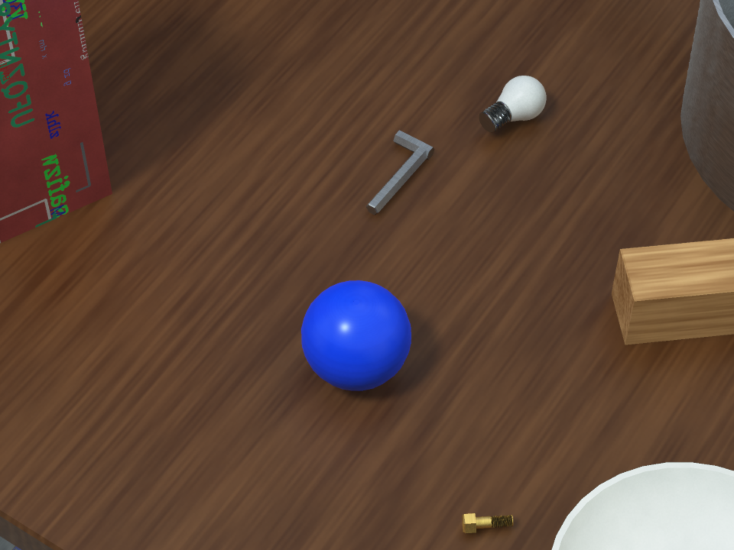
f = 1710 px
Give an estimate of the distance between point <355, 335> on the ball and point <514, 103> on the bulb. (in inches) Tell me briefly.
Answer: roughly 8.3 inches
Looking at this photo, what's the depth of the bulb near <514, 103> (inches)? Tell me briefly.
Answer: 38.9 inches.
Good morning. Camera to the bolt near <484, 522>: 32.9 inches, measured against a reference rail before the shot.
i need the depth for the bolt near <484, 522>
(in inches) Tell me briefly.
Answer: 32.9 inches, going by the figure you gave.
